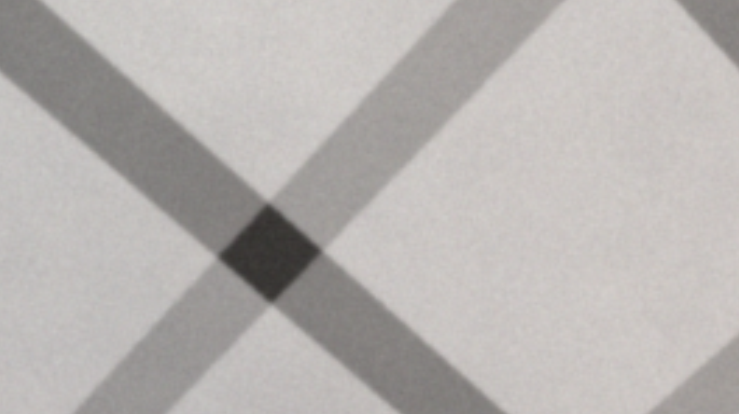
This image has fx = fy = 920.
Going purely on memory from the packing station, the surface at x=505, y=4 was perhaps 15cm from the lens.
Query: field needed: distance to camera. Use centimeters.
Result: Approximately 11.6cm.
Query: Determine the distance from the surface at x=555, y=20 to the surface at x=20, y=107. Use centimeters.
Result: It's about 6.5cm.
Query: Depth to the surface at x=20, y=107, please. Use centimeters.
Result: Estimated at 10.7cm.
